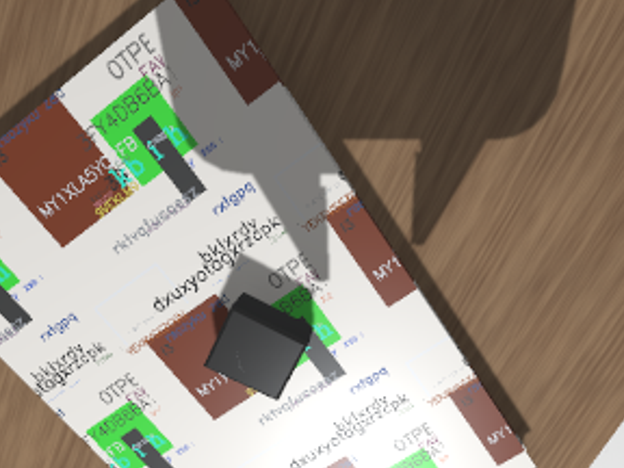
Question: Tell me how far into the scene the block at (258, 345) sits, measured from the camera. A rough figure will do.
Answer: It's about 20 cm away.

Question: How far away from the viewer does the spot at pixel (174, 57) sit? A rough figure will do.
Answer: About 22 cm from the camera.

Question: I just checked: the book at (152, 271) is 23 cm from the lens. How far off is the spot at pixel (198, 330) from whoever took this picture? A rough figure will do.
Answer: The depth is 23 cm.

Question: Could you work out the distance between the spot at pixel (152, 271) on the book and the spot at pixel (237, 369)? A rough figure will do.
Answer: Straight line: 6 cm.

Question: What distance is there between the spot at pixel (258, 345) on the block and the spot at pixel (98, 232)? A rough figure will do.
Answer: It comes to 8 cm.

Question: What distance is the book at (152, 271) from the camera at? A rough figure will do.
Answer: The stated value is 23 cm.

